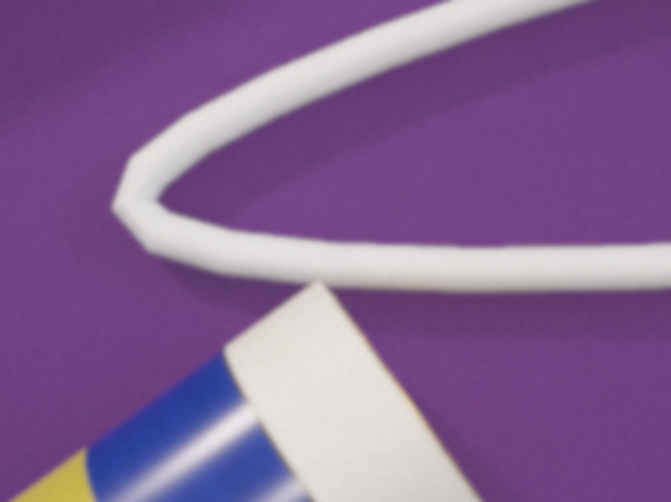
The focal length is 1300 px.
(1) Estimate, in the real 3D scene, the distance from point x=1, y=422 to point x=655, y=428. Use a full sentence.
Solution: A straight line from point x=1, y=422 to point x=655, y=428 would be 7.7 cm long.
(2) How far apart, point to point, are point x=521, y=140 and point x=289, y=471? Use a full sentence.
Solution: A string stretched from point x=521, y=140 to point x=289, y=471 would measure 5.6 cm.
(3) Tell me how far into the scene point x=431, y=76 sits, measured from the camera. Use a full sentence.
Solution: Seen from the camera, point x=431, y=76 lies at a depth of 15.9 cm.
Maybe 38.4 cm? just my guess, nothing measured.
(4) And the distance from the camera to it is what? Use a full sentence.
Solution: Point x=431, y=76 is at a depth of 15.9 cm.
